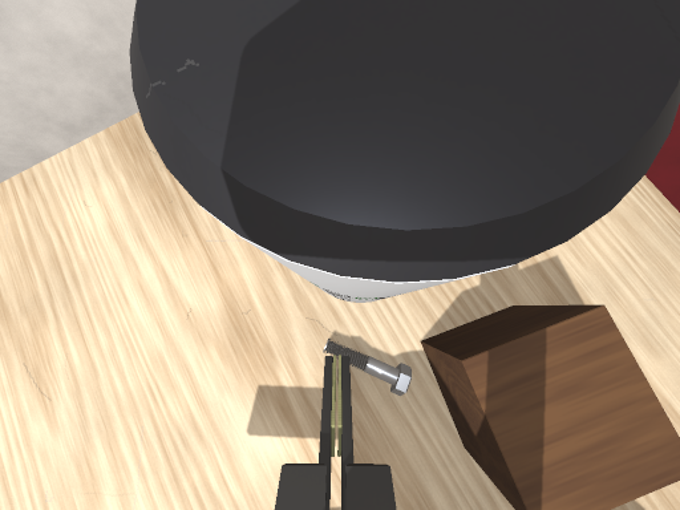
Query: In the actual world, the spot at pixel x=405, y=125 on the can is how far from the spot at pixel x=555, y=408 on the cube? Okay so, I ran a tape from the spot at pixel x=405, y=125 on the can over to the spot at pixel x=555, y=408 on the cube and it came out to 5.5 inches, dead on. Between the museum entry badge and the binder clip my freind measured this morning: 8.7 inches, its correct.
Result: 5.5 inches
